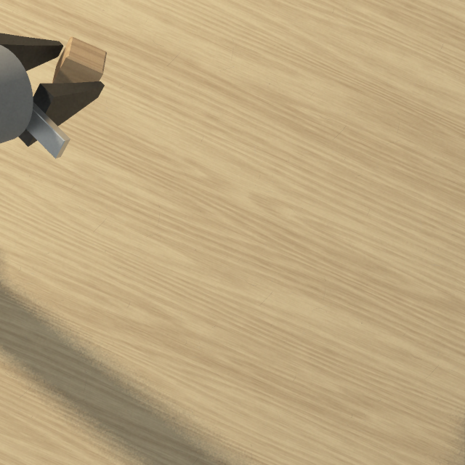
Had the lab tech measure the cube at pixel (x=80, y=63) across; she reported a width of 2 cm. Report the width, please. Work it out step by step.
Physical span = 2.0 cm (given)
Answer: 2.0 cm
